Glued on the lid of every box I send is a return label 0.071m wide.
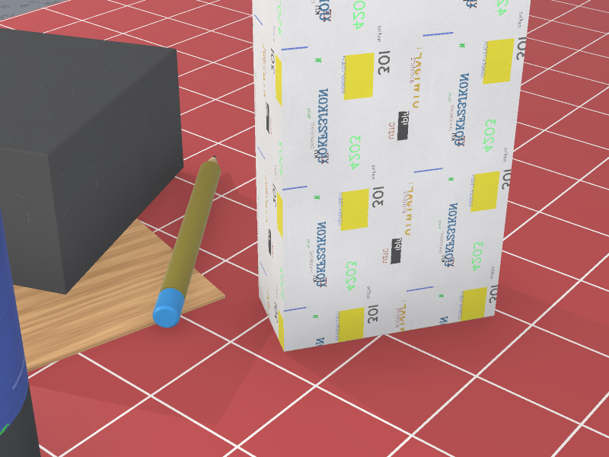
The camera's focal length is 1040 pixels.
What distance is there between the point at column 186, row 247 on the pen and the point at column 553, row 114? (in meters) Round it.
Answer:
0.26
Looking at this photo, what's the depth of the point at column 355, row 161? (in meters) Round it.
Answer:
0.37
